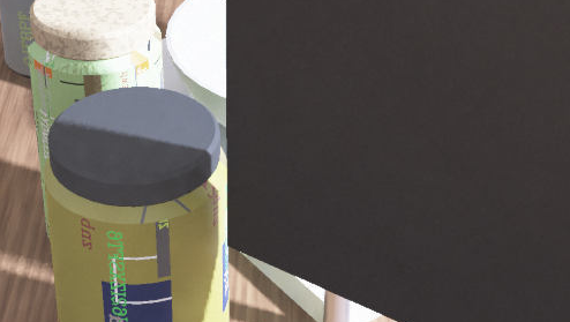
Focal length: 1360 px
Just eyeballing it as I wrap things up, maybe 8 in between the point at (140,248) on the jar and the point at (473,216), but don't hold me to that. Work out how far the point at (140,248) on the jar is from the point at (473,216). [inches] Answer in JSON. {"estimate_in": 6}
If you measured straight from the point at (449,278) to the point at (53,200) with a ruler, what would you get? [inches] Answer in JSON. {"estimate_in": 7}
